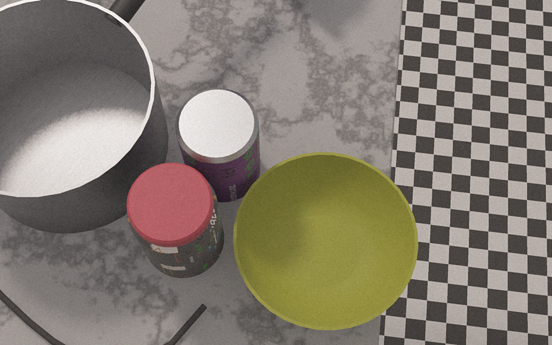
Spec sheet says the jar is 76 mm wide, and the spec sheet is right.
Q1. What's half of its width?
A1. It works out to 38 mm.

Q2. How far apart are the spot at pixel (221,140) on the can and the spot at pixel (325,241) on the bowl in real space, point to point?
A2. As the crow flies, the spot at pixel (221,140) on the can to the spot at pixel (325,241) on the bowl is 156 mm.

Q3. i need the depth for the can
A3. The can is at a depth of 625 mm.

